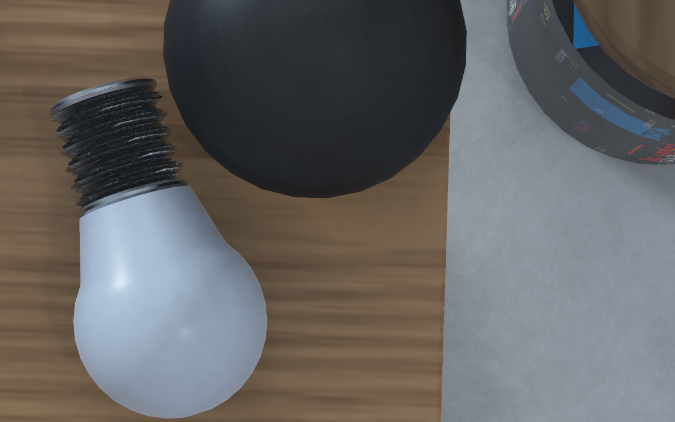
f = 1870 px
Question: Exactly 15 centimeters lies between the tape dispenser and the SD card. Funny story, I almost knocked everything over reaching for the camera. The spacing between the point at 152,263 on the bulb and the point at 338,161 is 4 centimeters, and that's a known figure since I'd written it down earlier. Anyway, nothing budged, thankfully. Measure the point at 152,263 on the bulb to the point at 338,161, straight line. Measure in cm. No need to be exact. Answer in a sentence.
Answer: Going straight from the point at 152,263 on the bulb to the point at 338,161 covers 4 centimeters.

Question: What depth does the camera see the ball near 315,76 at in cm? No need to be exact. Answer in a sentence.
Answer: Seen from the camera, the ball near 315,76 lies at a depth of 33 centimeters.

